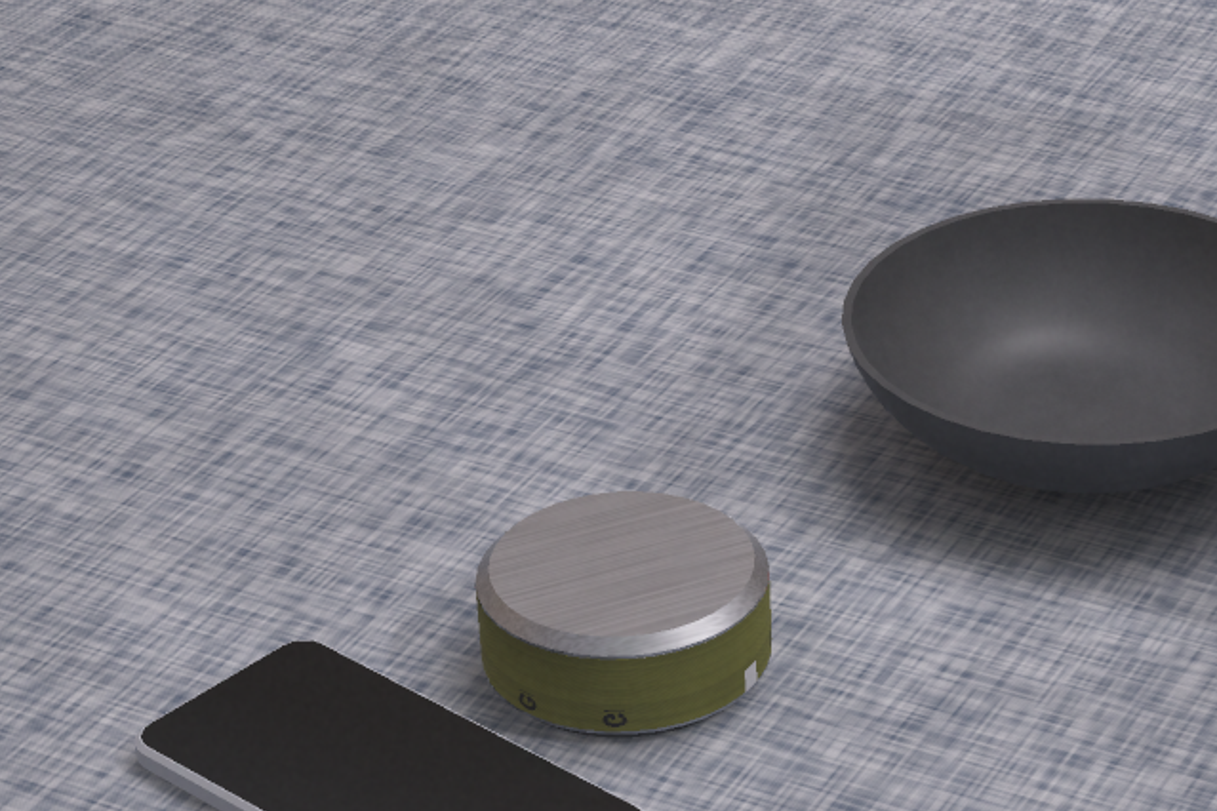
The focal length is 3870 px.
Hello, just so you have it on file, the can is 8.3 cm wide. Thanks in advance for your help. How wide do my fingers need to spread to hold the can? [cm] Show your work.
Real size = 8.3 cm (from the question)
So the width is 8.3 cm.
